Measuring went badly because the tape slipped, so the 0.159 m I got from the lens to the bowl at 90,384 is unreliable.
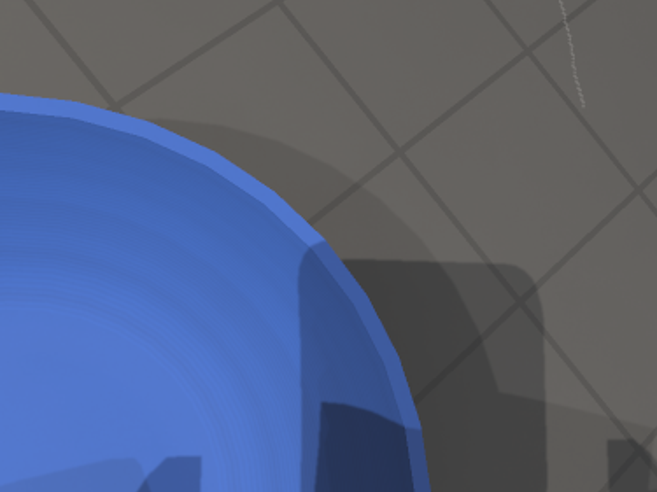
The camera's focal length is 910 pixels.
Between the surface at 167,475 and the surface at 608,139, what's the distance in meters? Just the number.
0.129
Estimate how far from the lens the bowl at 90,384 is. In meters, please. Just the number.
0.18
